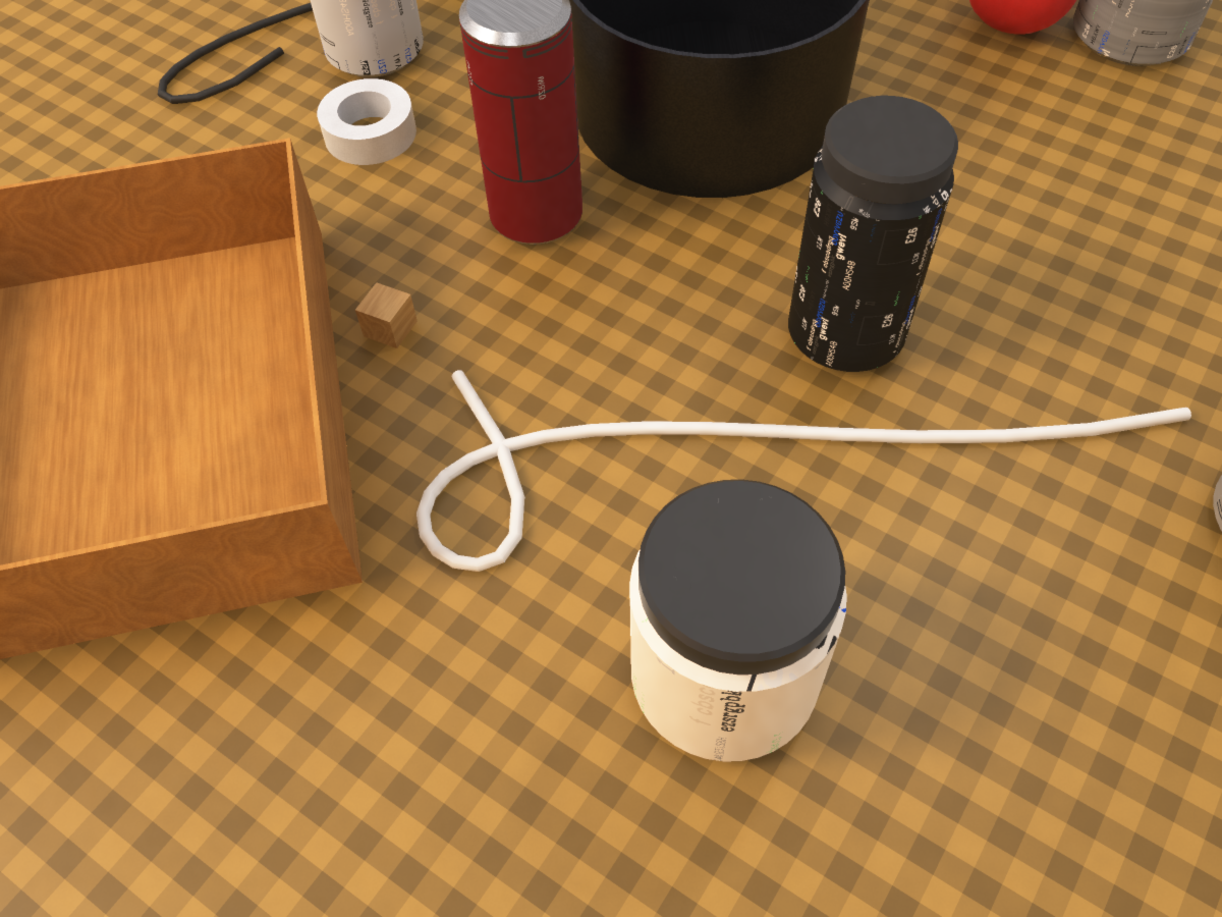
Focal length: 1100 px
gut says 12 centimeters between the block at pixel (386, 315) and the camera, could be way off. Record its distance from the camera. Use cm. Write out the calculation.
Physical span ≈ 3.0 cm
Edges: (359, 305), (414, 325)
Span in pixels = √((414 − 359)² + (325 − 305)²) = 59 px
Distance from the camera = focal length × physical span ÷ span in pixels = 1100 × 3.0 ÷ 59 = 55.9 cm
